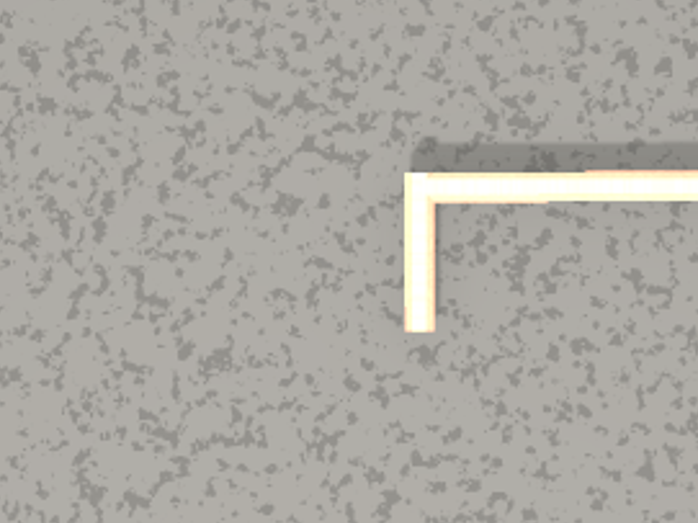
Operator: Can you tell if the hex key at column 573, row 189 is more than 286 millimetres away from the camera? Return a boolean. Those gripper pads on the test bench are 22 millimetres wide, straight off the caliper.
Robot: false
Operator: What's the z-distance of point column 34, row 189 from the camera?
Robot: 256 millimetres
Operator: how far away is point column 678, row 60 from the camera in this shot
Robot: 246 millimetres
